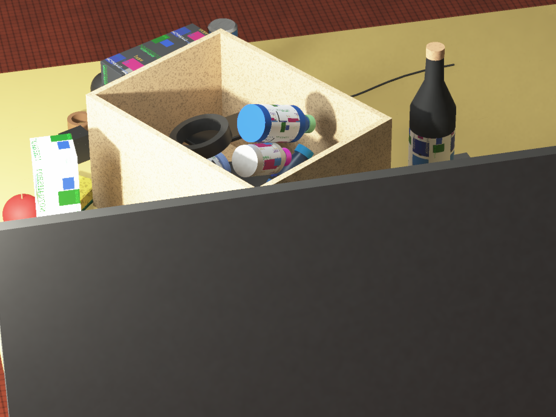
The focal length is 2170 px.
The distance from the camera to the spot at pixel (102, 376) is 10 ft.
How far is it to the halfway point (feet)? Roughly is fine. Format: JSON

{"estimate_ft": 5}

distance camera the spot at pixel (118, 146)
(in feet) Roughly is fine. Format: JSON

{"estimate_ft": 11}

